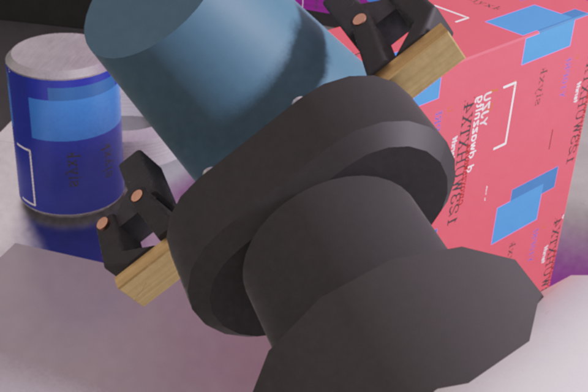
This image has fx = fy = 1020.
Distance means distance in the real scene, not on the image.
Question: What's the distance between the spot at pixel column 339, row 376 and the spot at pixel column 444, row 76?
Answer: It comes to 9 inches.

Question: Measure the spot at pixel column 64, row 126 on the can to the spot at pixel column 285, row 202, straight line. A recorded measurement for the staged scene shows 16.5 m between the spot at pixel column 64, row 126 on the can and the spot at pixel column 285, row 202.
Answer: That 16.5 m doesn't fit this picture. I'd estimate 16.5 inches.

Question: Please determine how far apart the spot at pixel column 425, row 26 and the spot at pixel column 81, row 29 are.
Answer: Looks like 128.4 inches.

